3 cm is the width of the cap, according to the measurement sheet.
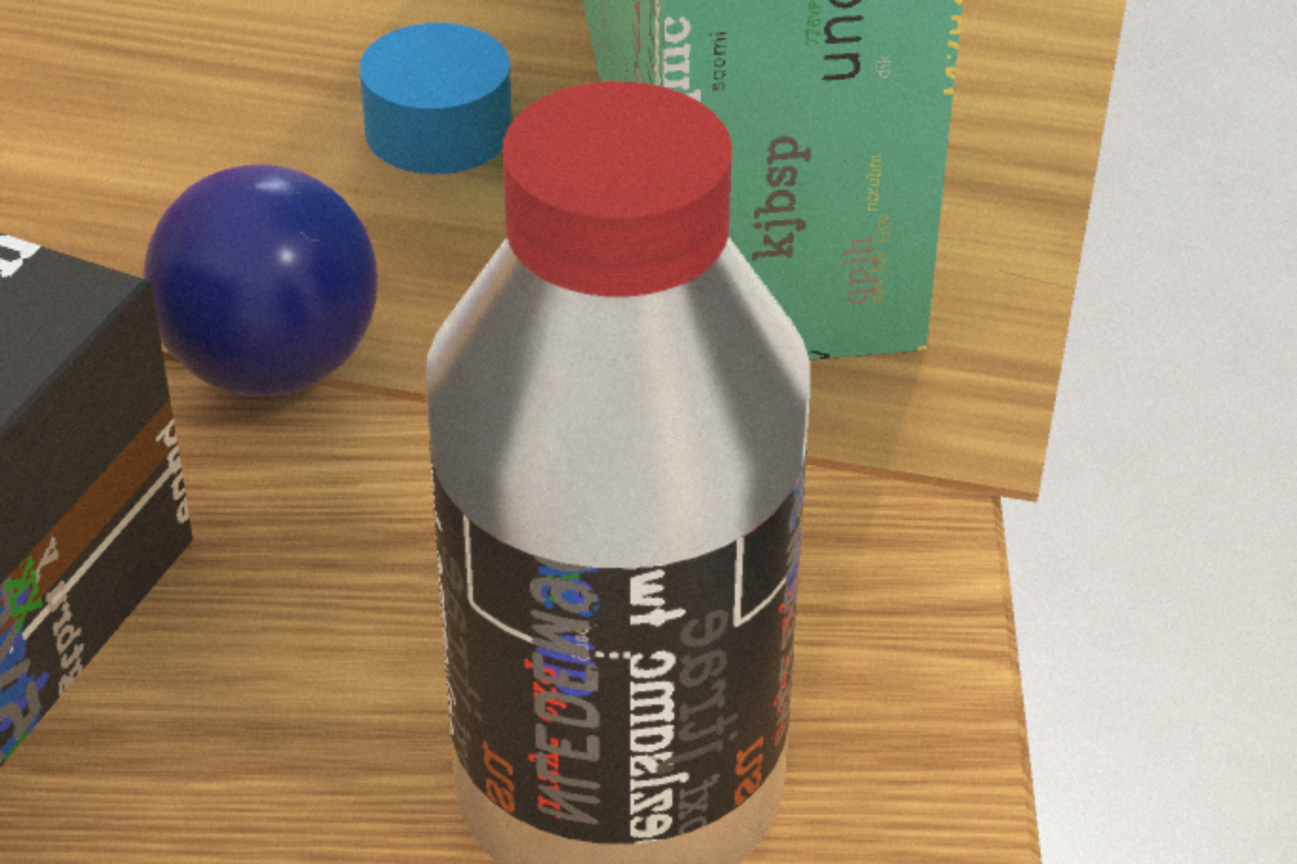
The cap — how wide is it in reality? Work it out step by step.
True size ≈ 3.0 cm, as given
So the width is 3.0 cm.
